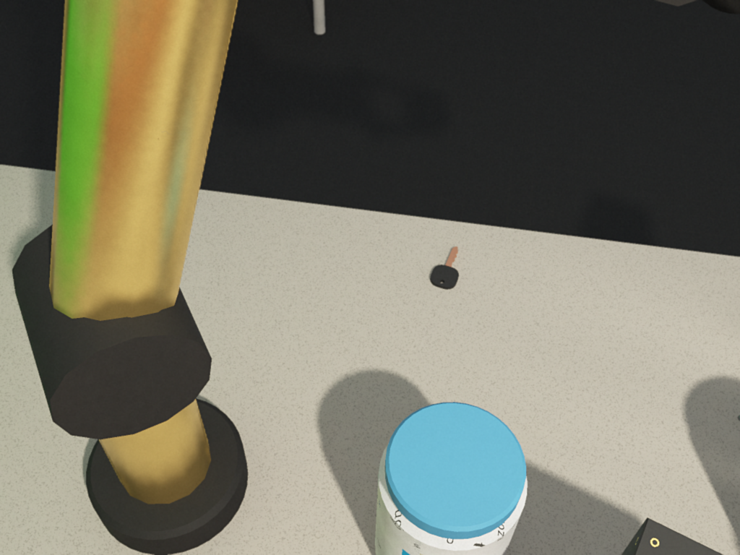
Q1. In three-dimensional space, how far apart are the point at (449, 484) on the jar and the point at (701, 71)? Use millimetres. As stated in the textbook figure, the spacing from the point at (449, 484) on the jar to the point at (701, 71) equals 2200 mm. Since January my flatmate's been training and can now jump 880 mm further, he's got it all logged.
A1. Straight line: 2200 mm.

